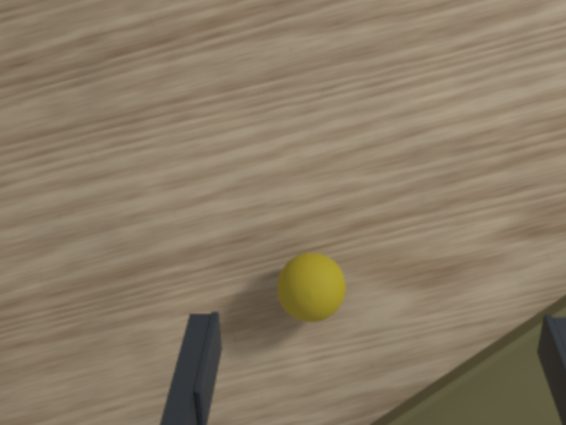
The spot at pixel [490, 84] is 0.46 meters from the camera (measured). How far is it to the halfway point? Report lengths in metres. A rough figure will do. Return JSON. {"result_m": 0.23}
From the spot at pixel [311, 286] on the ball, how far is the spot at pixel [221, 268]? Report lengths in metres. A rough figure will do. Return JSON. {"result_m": 0.07}
